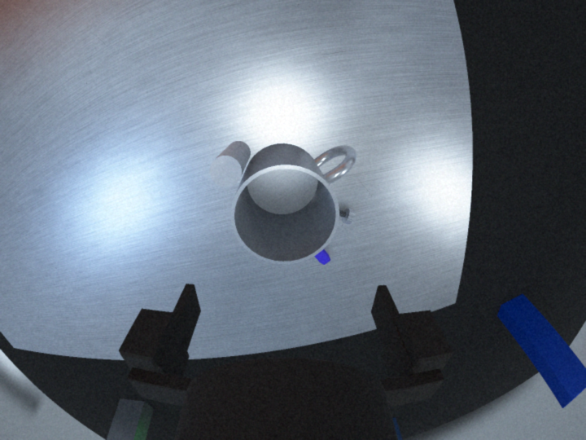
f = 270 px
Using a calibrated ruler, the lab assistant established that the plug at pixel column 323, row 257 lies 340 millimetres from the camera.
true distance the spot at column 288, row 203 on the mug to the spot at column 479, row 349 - 2682 millimetres
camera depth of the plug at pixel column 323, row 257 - 340 millimetres
